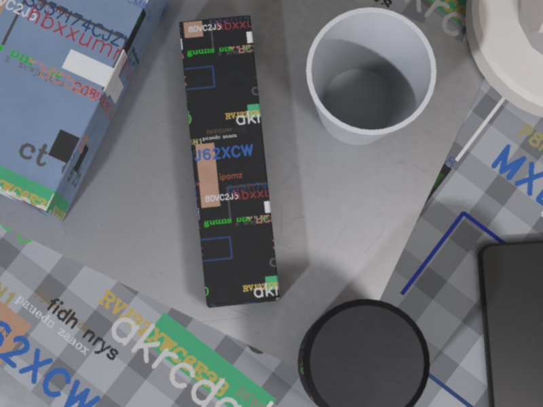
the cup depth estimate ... 88.4 cm
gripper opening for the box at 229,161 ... 4.6 cm
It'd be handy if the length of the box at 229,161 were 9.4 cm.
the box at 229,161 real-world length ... 18.7 cm
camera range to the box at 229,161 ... 84.1 cm
